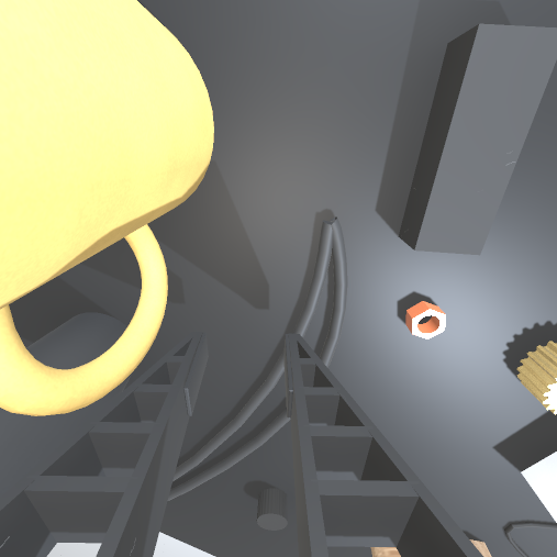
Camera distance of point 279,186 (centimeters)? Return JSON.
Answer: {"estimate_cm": 13}
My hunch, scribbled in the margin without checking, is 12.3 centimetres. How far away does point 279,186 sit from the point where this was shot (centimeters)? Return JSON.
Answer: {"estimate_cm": 13}
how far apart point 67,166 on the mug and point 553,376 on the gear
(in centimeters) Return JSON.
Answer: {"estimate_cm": 20.9}
